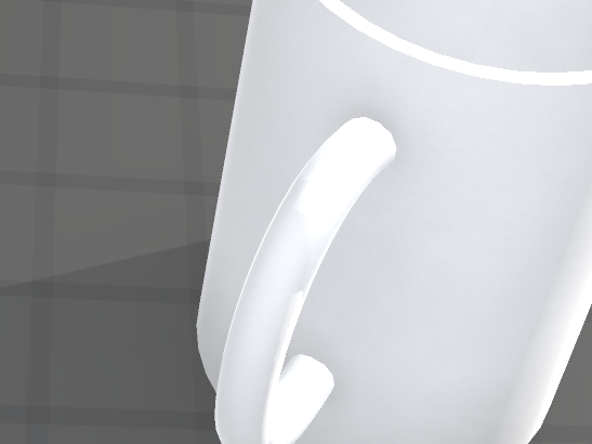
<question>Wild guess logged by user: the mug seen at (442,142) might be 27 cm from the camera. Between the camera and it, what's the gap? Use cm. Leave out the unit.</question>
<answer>28</answer>
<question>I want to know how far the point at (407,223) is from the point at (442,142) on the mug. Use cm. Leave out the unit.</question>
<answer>2</answer>
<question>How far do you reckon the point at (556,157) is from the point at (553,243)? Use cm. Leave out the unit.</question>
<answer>2.2</answer>
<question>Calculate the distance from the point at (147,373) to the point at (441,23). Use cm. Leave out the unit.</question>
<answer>9.4</answer>
